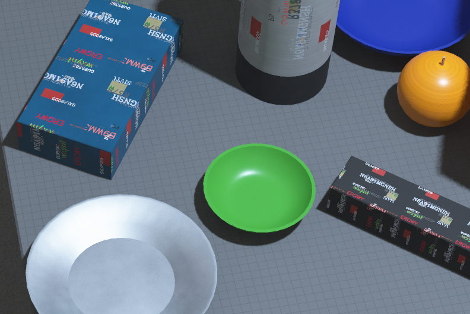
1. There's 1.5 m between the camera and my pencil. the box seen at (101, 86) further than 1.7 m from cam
No.
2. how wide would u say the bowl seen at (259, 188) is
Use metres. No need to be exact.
Approximately 0.1 m.
